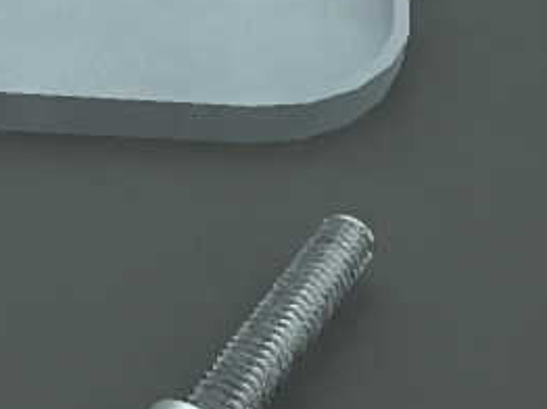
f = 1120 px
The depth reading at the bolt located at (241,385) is 189 mm.
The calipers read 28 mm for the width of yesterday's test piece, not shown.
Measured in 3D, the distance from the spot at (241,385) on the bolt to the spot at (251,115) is 74 mm.
